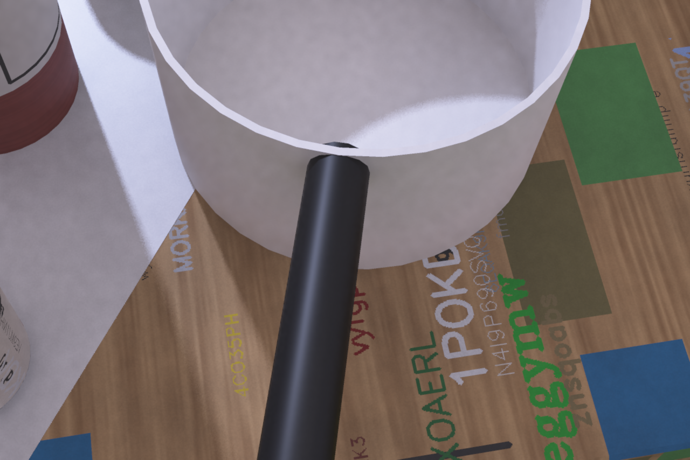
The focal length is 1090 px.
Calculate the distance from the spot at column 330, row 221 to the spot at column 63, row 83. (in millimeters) Approximately 178 millimetres.
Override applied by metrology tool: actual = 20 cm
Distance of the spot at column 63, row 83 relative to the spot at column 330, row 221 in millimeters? 200 millimetres.
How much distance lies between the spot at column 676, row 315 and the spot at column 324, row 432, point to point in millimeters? Approximately 227 millimetres.
